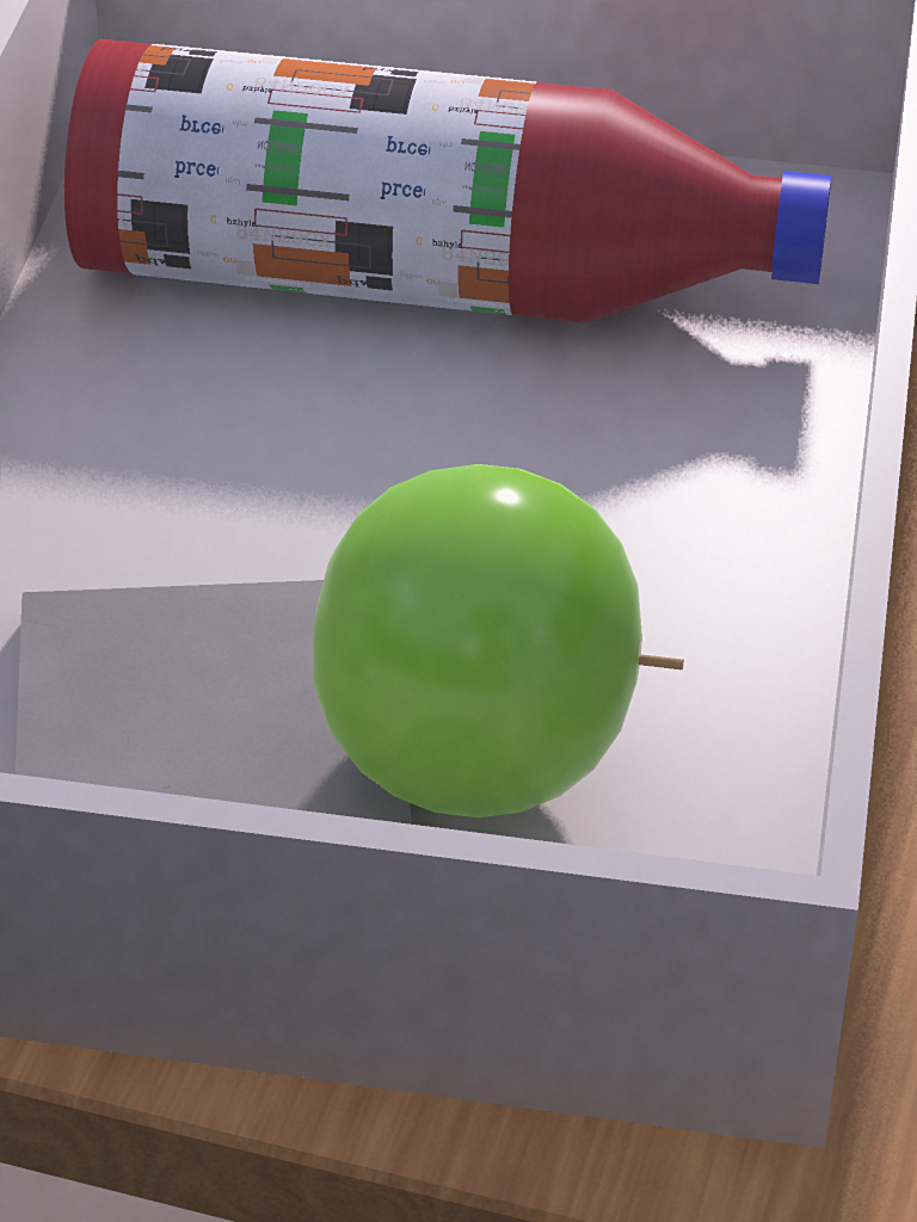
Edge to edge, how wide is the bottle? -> 64 millimetres
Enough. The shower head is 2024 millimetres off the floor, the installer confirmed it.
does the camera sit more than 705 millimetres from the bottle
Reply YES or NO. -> YES
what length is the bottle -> 208 millimetres
